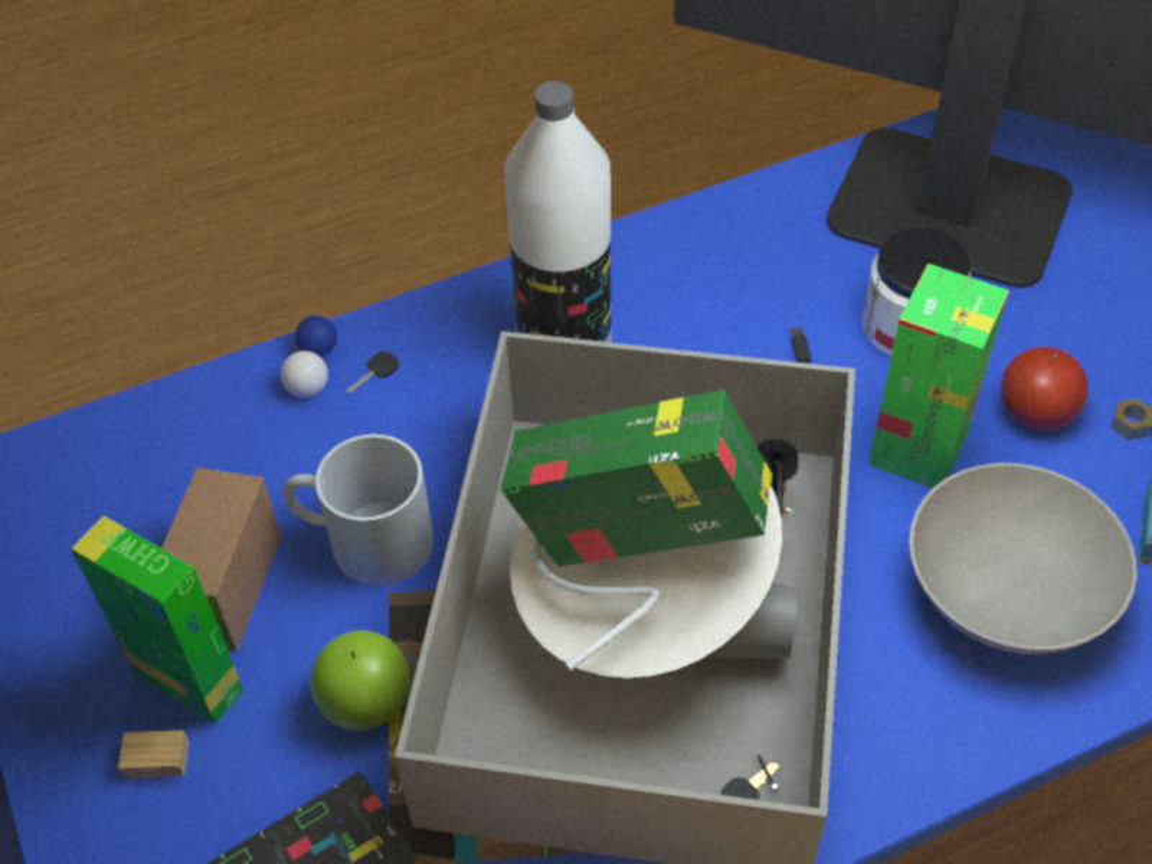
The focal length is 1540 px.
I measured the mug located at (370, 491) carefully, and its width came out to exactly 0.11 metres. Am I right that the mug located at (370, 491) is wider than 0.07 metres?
yep

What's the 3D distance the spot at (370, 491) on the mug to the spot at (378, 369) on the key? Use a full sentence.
The segment joining the spot at (370, 491) on the mug and the spot at (378, 369) on the key has a length of 0.18 metres.

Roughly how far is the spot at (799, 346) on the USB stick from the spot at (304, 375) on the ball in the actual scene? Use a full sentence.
A string stretched from the spot at (799, 346) on the USB stick to the spot at (304, 375) on the ball would measure 0.54 metres.

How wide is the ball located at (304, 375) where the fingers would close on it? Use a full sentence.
The span of the ball located at (304, 375) from edge to edge is 0.05 metres.

